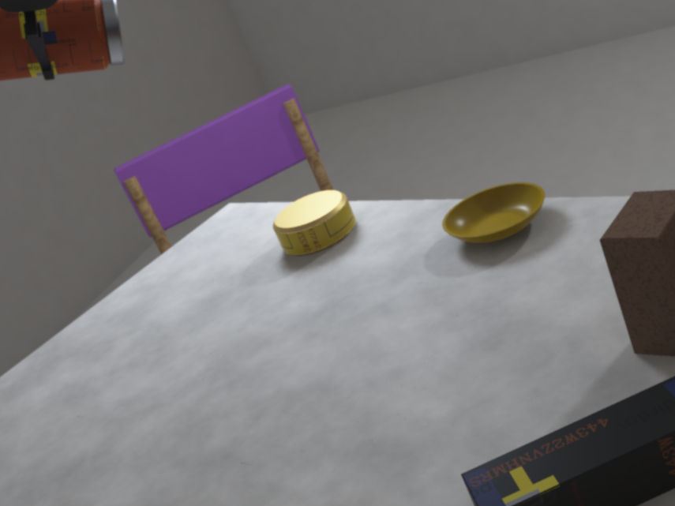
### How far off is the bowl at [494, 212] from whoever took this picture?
890 mm

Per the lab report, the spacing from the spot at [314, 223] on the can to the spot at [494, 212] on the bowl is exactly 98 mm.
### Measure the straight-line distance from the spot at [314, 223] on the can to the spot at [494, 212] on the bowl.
98 mm

